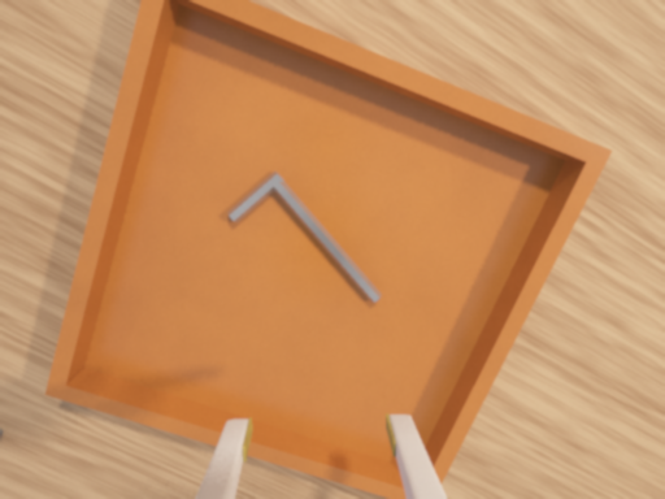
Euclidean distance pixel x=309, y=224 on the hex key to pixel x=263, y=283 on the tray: 3.5 centimetres
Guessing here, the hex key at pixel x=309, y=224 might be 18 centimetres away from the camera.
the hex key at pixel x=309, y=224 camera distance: 18.3 centimetres
